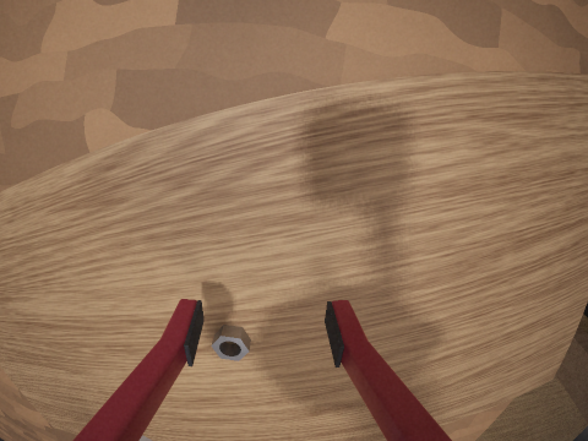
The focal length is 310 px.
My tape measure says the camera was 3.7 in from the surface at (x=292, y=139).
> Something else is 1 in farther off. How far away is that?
4.7 in
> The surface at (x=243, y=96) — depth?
3.5 in
